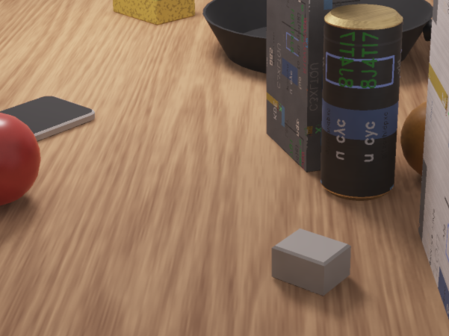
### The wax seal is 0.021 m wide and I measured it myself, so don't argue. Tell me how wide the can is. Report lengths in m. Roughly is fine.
0.05 m

